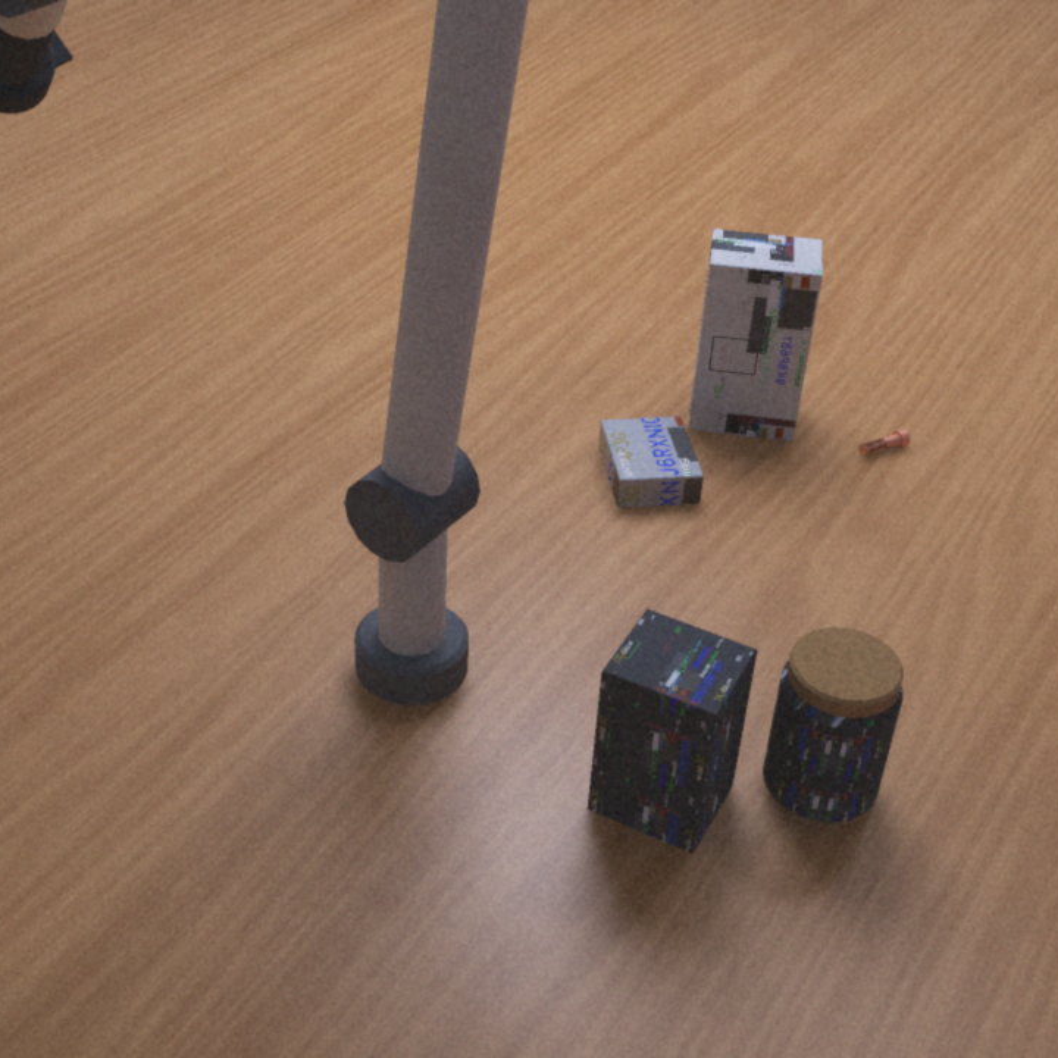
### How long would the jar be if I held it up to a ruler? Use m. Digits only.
0.126

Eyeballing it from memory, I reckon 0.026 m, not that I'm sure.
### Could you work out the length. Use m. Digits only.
0.126

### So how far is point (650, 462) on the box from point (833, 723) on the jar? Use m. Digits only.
0.373

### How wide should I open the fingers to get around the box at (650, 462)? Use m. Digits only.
0.075

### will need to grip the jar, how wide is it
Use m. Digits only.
0.074

